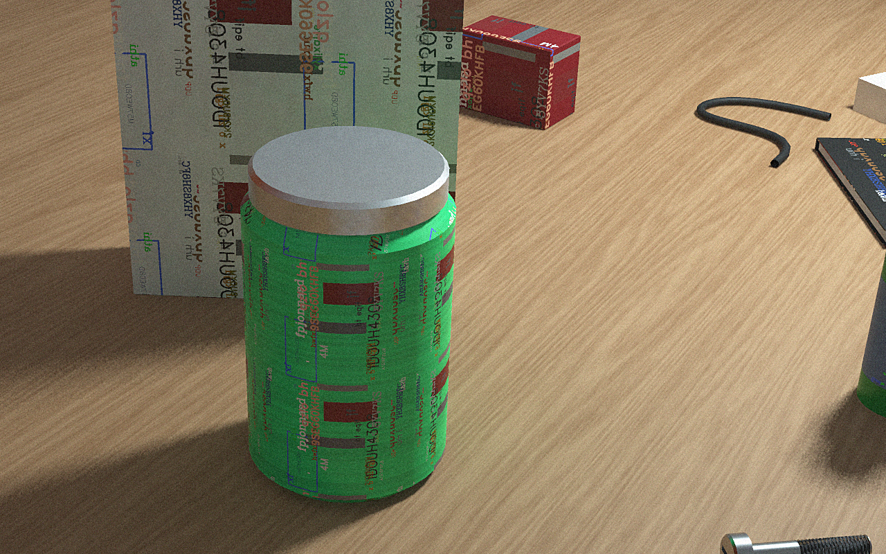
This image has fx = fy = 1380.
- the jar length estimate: 0.161 m
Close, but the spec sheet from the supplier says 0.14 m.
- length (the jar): 0.14 m
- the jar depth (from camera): 0.474 m
